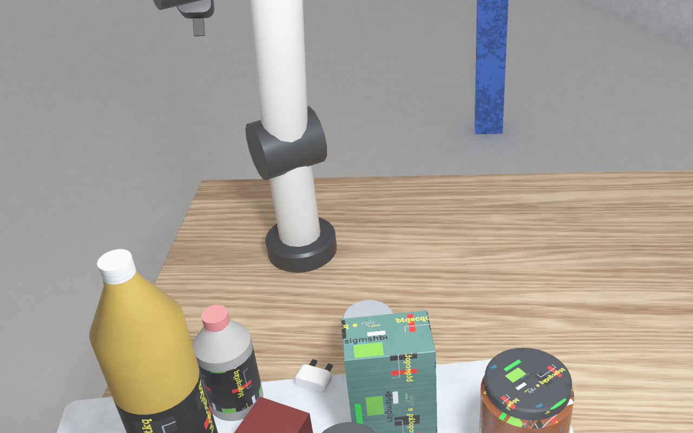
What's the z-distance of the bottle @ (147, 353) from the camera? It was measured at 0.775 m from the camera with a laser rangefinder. You said it's 0.775 m.
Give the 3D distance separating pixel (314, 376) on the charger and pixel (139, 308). I get 0.36 m.
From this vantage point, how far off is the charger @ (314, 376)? Depth: 1.058 m.
